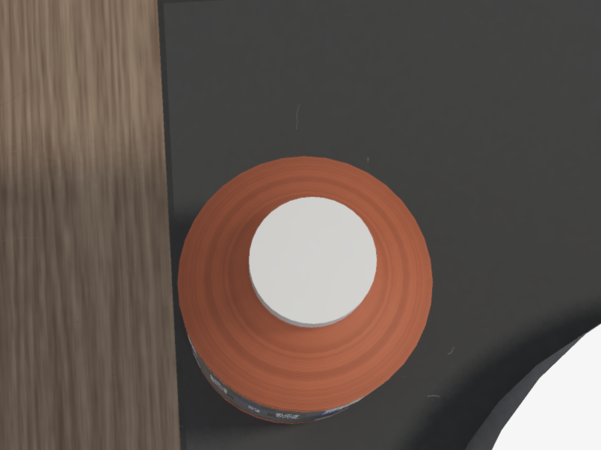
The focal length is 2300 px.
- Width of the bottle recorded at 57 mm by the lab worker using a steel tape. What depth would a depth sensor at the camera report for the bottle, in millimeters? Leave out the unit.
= 463
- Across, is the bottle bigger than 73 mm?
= No.
